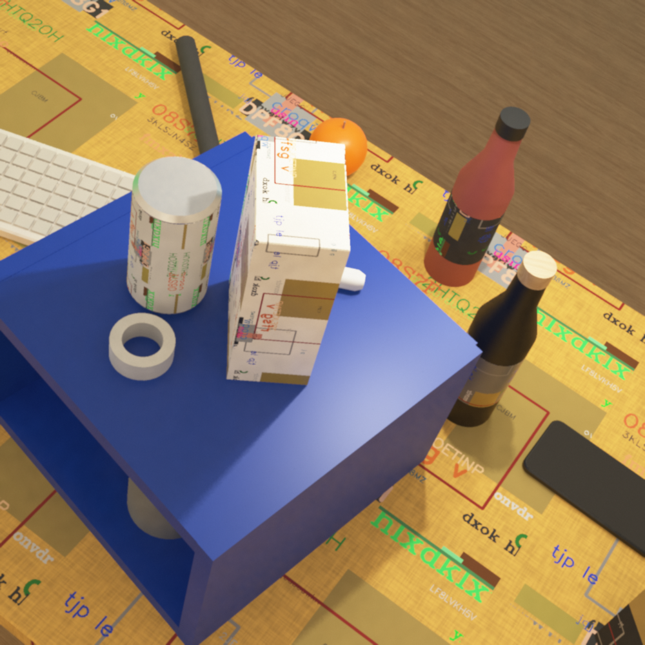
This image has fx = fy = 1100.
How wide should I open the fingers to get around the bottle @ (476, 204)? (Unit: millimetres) 58 mm.
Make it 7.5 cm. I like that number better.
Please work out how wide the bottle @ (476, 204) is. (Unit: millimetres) 58 mm.
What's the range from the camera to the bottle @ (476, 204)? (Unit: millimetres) 1107 mm.
